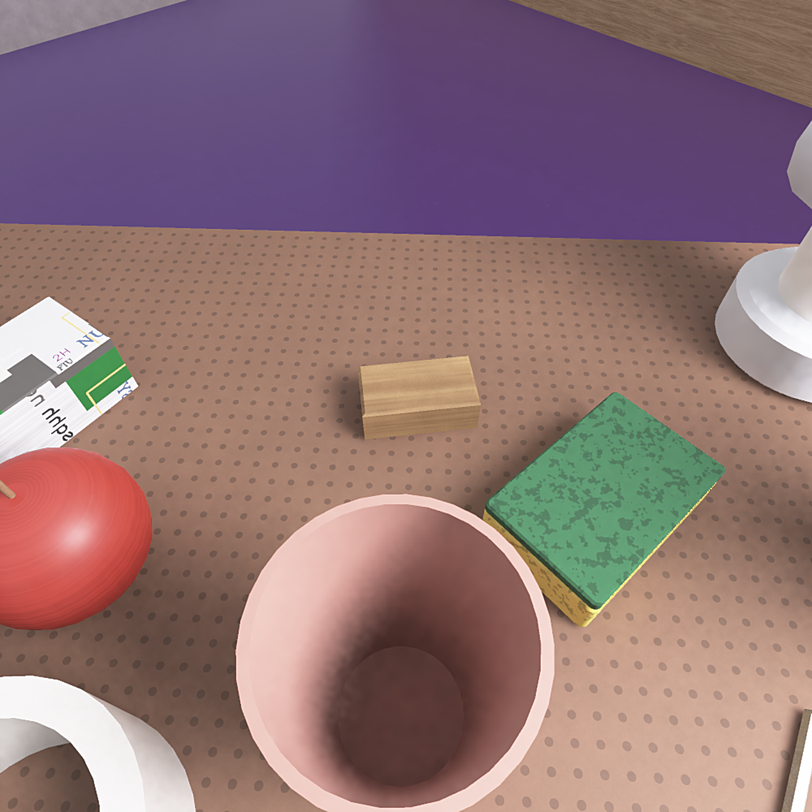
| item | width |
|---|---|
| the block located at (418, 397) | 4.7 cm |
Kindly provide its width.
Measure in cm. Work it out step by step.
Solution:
Real size: about 4.7 cm (given)
So the width is 4.7 cm.
